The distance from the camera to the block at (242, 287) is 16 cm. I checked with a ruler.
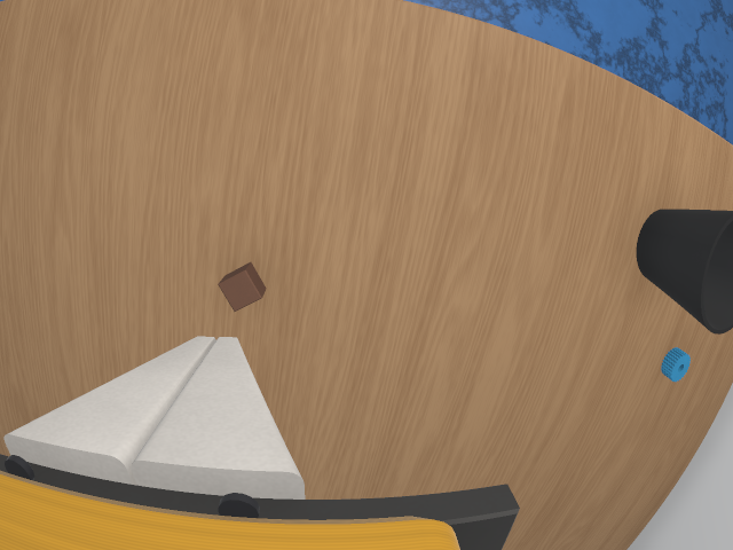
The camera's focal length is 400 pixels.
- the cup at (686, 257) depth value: 14.6 cm
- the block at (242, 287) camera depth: 16 cm
